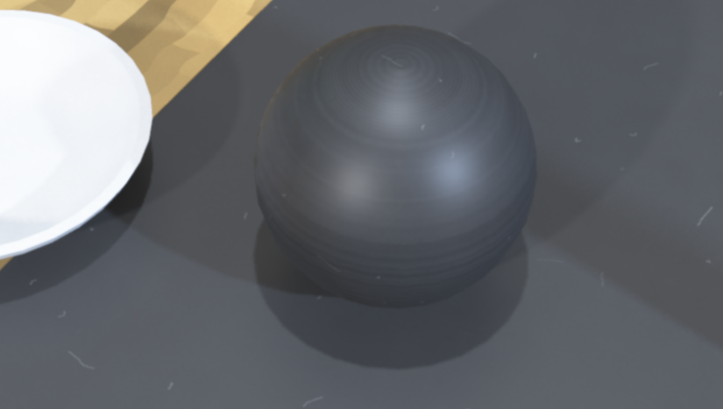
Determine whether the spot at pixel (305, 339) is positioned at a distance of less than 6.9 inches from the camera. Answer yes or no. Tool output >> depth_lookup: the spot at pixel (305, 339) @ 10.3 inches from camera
no

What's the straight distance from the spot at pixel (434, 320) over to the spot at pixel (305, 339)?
approximately 1.1 inches

